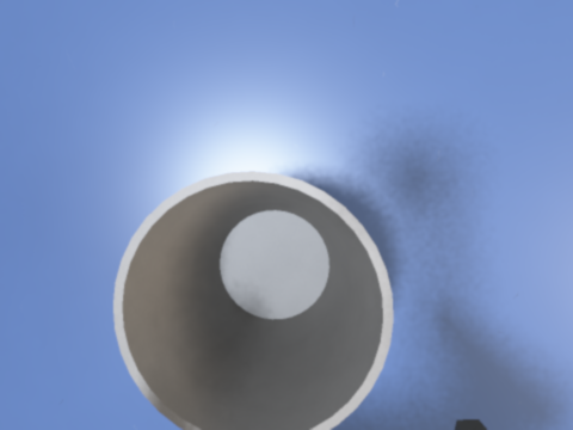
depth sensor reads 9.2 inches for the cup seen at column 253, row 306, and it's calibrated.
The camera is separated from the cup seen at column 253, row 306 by 9.2 inches.
